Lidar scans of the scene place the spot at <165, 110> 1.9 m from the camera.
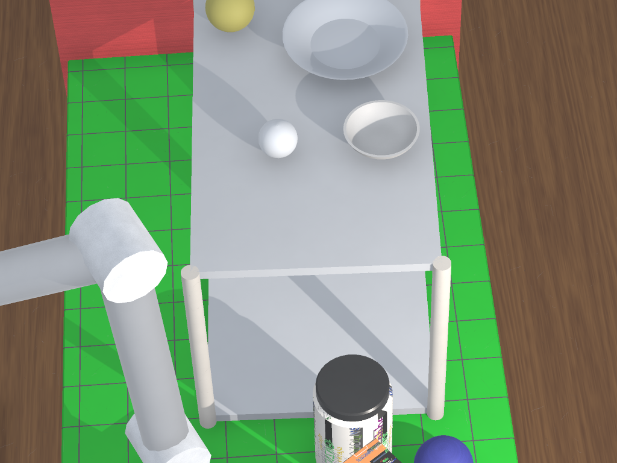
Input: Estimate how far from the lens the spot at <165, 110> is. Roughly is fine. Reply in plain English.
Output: You said it's 1.9 m.
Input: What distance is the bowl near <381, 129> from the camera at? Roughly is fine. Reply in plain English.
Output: The depth is 1.6 m.
